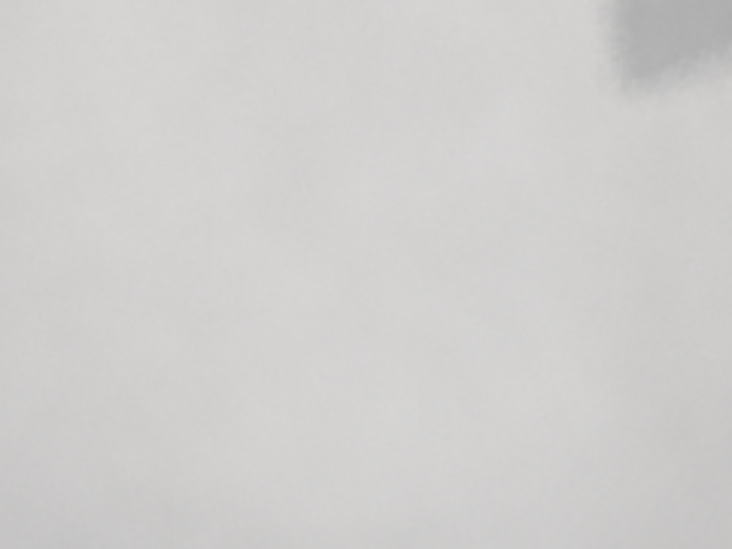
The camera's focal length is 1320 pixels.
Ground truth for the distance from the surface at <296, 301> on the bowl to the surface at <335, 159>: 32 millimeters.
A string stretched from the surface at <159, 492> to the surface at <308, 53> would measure 104 millimeters.
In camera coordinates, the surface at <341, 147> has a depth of 274 millimeters.
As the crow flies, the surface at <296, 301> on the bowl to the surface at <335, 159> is 32 millimeters.
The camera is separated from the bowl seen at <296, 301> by 283 millimeters.
